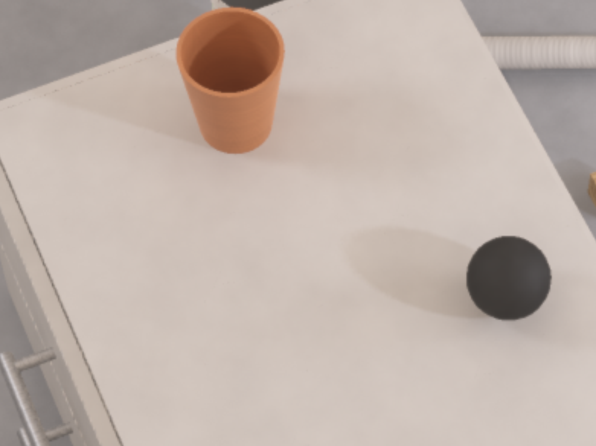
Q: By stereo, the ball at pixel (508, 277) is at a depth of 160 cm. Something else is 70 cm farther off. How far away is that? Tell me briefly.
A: That would be 230 cm.
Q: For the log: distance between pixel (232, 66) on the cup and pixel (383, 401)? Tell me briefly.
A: Taking depth into account, pixel (232, 66) on the cup and pixel (383, 401) are 26 cm apart.
